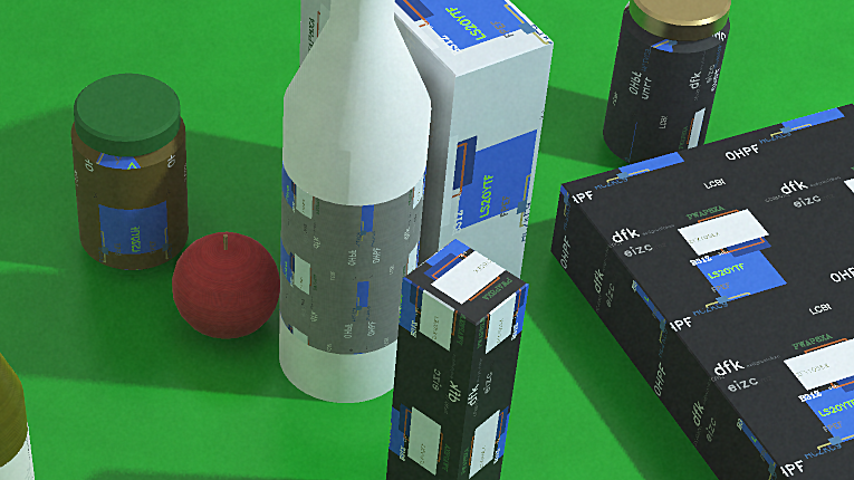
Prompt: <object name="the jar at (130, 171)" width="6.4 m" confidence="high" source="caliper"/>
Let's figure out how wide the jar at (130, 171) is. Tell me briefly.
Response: 6.4 m can't be right. It looks like about 6.4 centimetres.

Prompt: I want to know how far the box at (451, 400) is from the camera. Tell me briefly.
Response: 95.2 centimetres or so.

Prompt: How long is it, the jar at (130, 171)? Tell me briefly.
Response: About 11.6 centimetres, I think.

